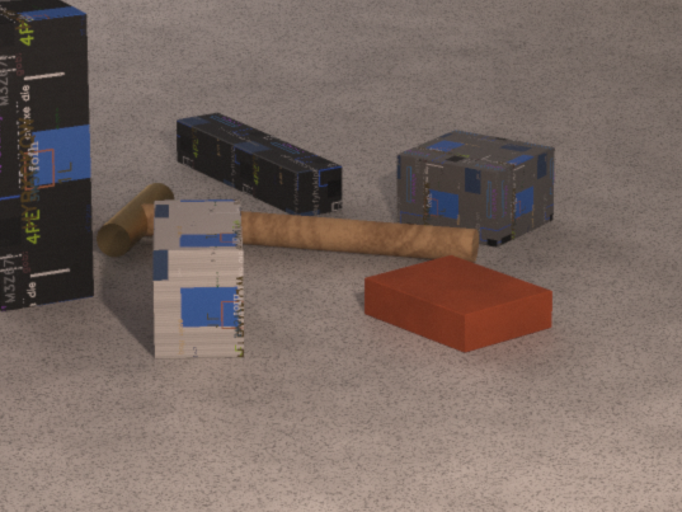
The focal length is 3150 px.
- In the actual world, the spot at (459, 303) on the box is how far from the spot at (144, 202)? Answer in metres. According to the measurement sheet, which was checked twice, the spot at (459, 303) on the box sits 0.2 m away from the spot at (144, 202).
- You said it's 0.2 m.
